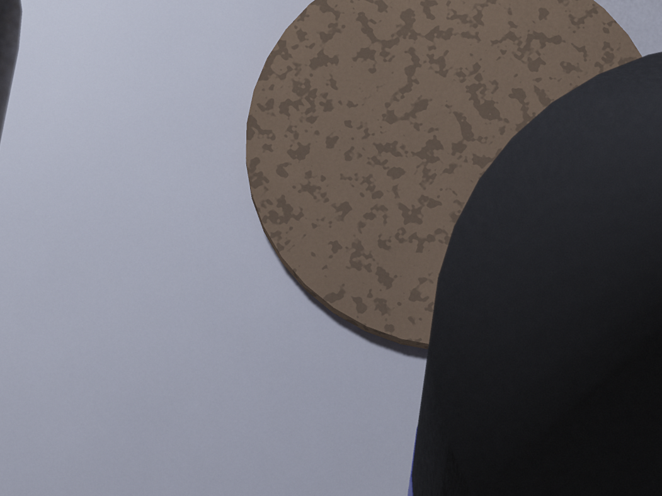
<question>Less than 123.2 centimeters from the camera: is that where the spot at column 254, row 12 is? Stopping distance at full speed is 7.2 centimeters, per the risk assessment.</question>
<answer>yes</answer>
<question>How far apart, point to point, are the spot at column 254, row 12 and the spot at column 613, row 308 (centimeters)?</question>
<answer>Looks like 31.4 centimeters.</answer>
